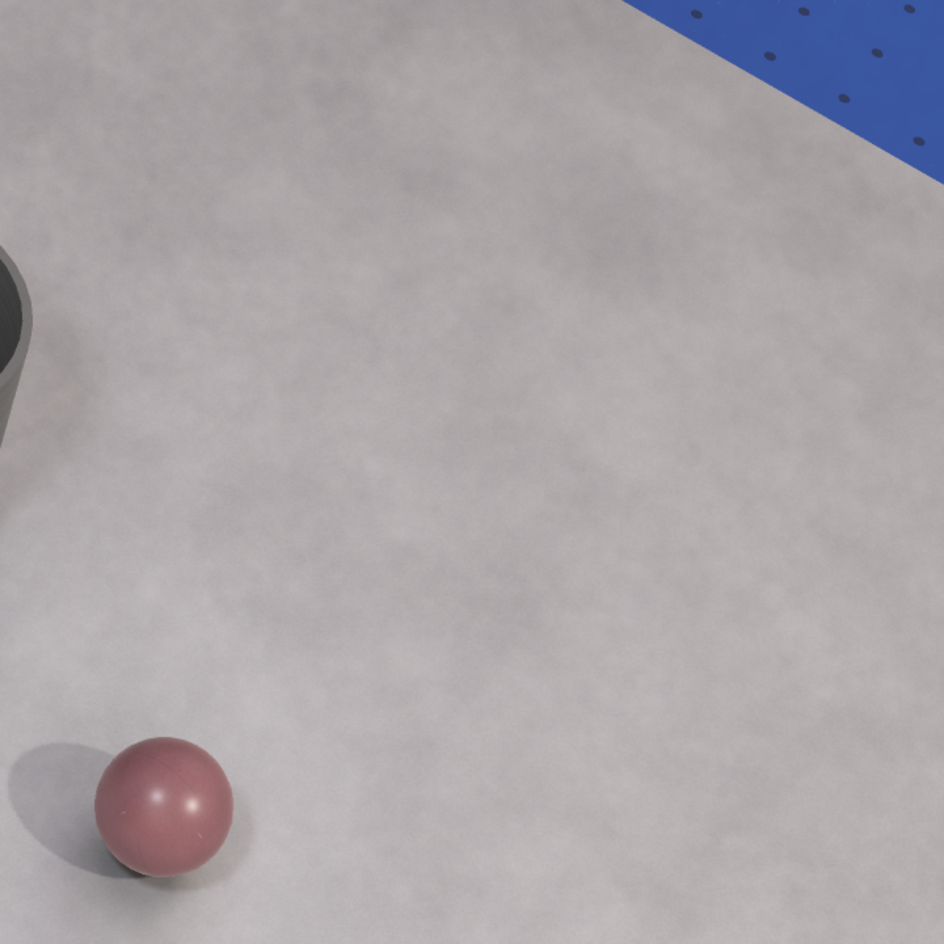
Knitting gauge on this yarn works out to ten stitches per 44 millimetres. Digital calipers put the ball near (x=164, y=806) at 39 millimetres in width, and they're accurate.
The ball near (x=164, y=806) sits 982 millimetres from the camera.
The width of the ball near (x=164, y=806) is 39 millimetres.
